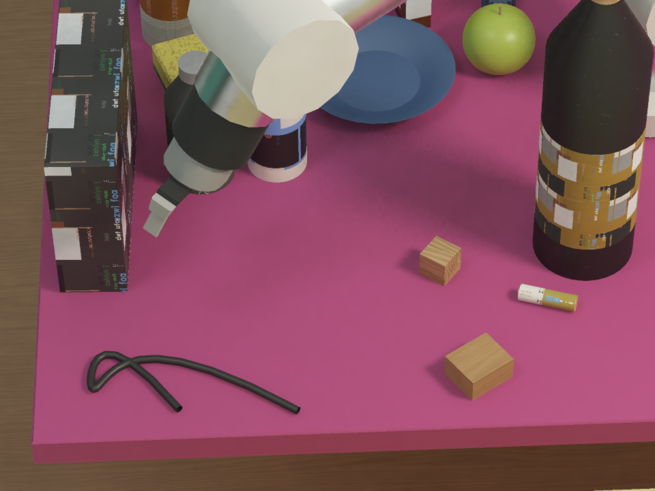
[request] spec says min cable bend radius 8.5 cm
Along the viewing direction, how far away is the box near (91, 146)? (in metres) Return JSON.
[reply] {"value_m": 2.18}
